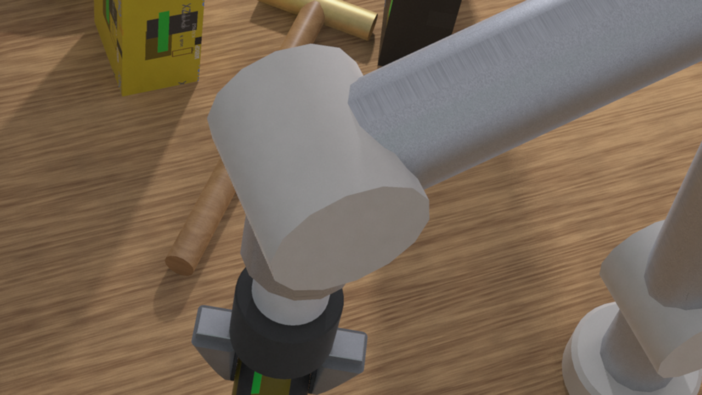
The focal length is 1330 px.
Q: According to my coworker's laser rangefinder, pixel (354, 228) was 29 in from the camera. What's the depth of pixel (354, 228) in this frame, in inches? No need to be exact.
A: 29 in
